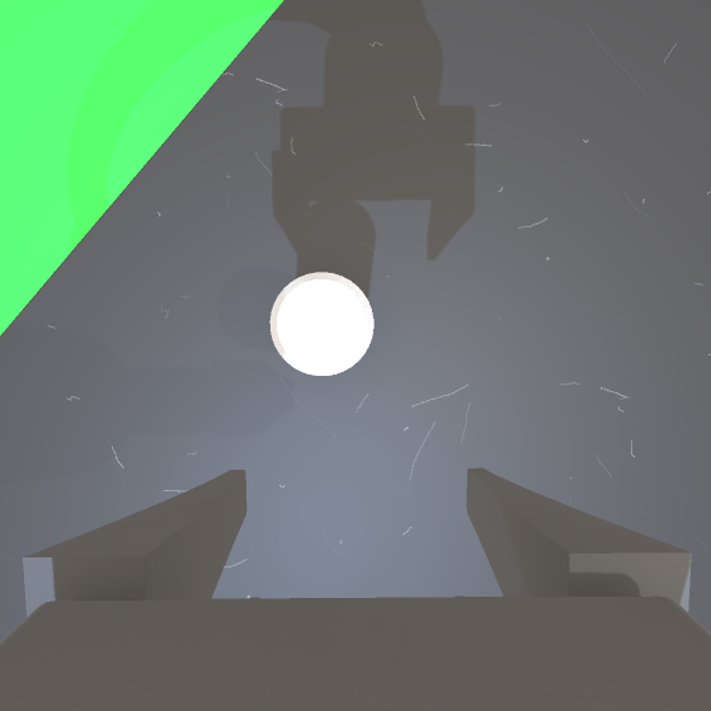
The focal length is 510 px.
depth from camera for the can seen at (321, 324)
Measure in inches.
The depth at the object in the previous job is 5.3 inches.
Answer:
10.2
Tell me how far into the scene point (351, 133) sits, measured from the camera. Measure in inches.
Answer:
15.1
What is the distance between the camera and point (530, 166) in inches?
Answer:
15.3
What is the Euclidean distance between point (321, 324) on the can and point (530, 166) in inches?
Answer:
9.2
